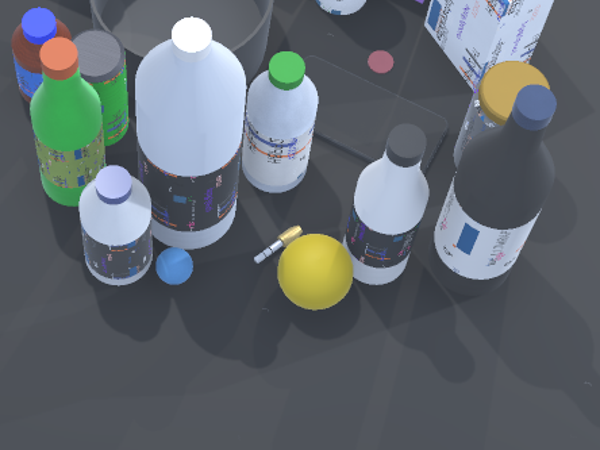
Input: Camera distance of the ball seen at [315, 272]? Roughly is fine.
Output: About 1.4 meters
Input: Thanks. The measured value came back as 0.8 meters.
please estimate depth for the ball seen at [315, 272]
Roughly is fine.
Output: 0.8 meters
